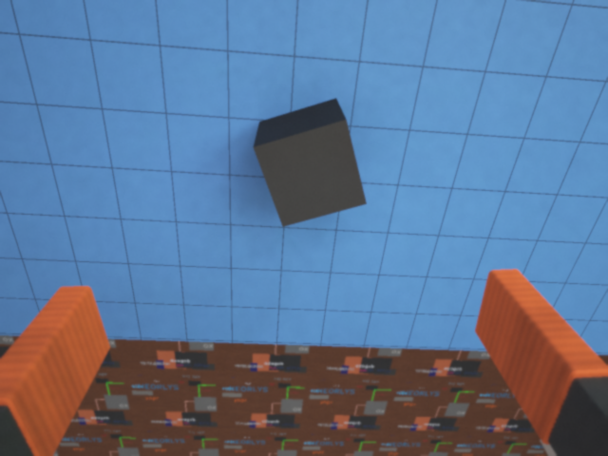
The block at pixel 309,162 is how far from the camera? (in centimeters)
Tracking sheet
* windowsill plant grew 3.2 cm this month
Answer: 16.2 cm.
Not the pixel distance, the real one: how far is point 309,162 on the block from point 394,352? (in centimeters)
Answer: 159.2 cm.
